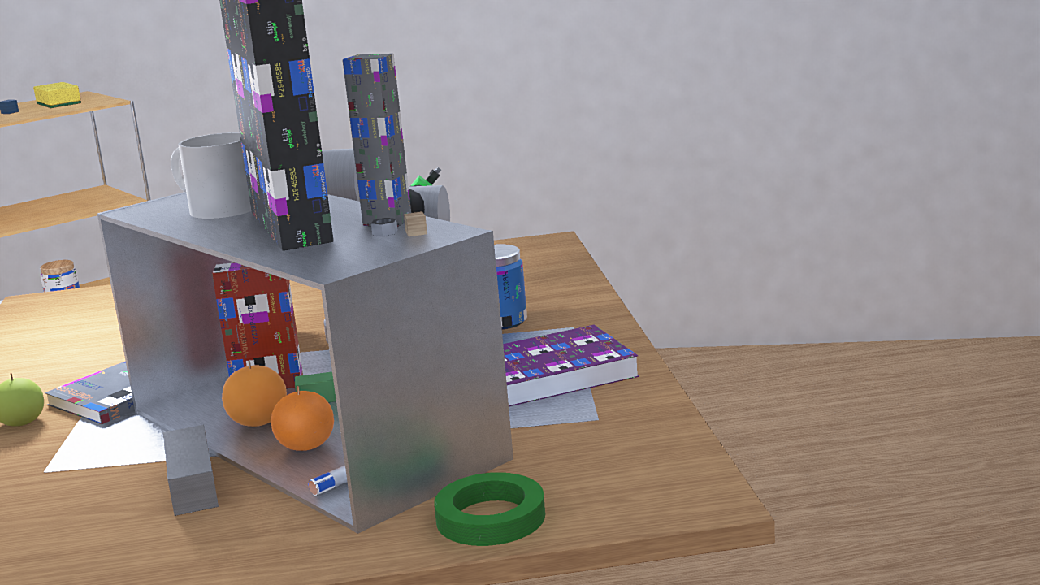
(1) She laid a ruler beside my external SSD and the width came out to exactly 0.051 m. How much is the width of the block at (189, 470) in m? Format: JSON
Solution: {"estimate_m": 0.05}
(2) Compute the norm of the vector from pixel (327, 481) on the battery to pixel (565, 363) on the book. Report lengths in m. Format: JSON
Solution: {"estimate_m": 0.38}
